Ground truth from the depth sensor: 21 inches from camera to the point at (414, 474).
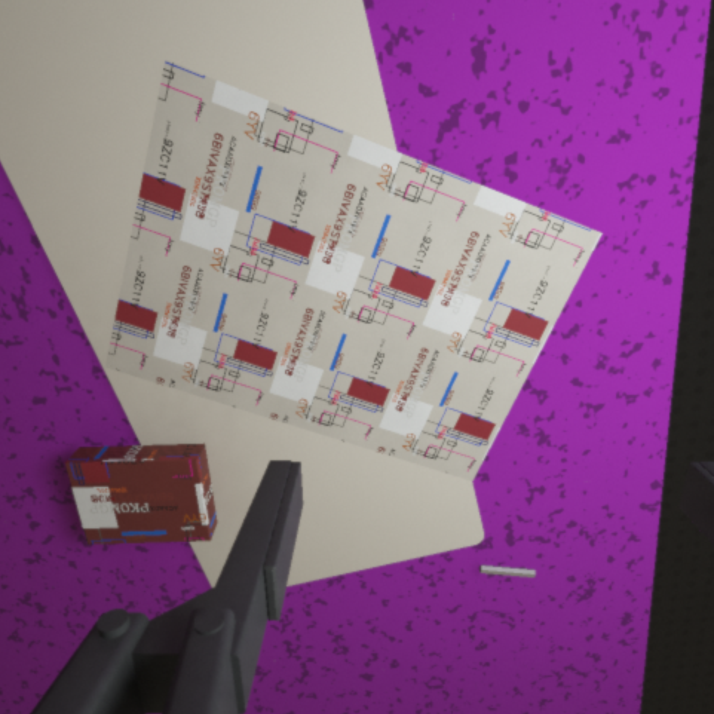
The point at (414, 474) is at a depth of 21 inches.
